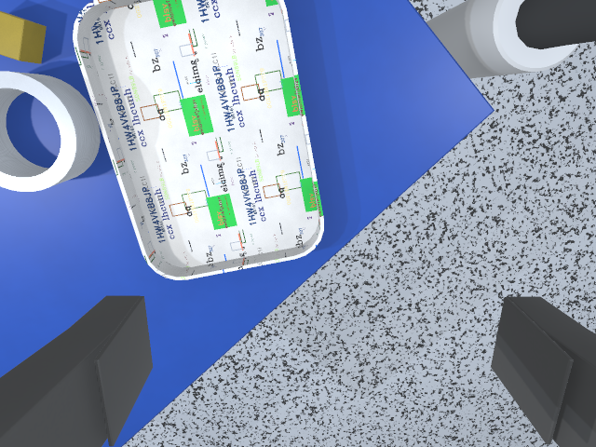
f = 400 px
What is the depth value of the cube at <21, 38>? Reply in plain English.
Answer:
338 mm from the camera.
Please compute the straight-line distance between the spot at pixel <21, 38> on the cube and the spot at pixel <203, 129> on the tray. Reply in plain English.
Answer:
Close to 164 mm.
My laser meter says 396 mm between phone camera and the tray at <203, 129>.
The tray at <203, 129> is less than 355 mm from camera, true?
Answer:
No.
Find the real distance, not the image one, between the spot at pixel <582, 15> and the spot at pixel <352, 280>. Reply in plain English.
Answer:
1061 mm
